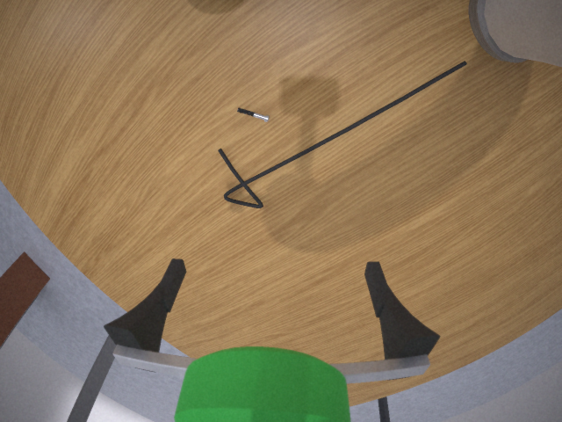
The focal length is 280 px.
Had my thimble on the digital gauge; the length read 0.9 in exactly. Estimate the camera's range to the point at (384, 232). 12.8 in
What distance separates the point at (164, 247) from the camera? 14.3 in
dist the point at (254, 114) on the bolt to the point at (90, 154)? 8.7 in
